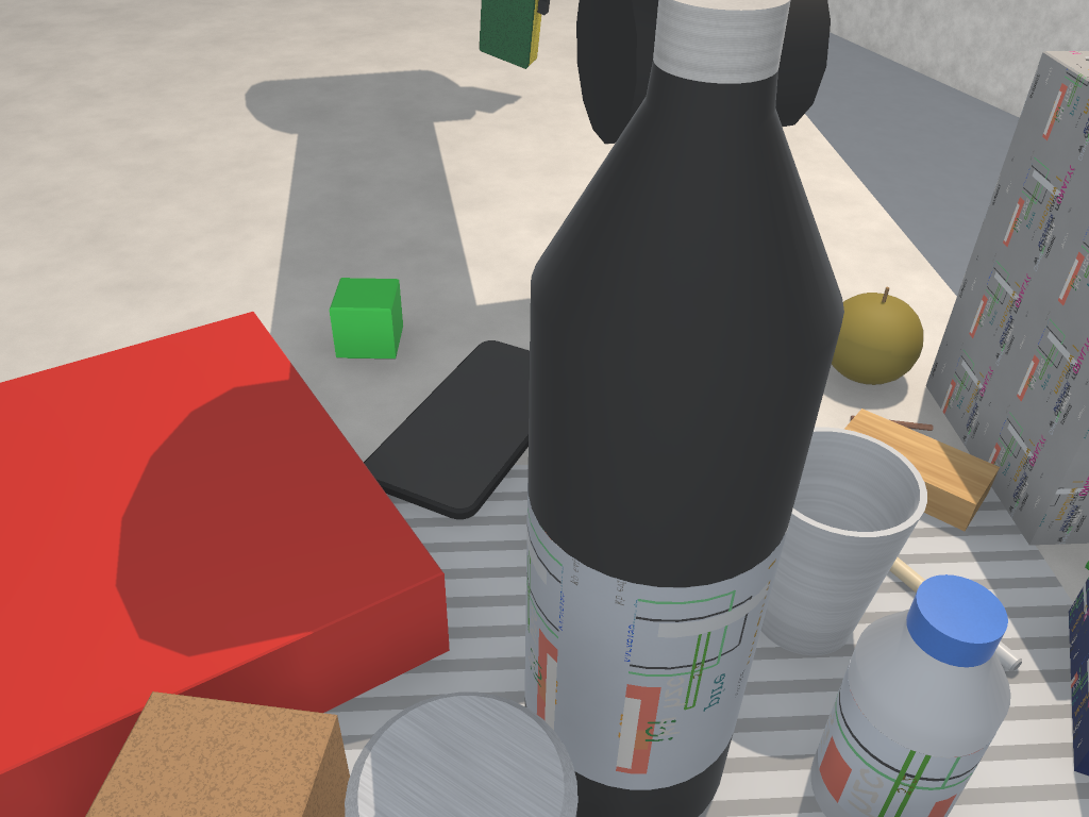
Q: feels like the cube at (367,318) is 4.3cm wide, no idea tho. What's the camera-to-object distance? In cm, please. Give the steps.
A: True span ≈ 4.8 cm
Opposite edges: (330, 317), (402, 319)
Span in pixels = √((402 − 330)² + (319 − 317)²) = 72 px
Focal length ≈ 910 px
Depth = focal length × true span / span in pixels = 910 × 4.8 / 72 = 60.7 cm
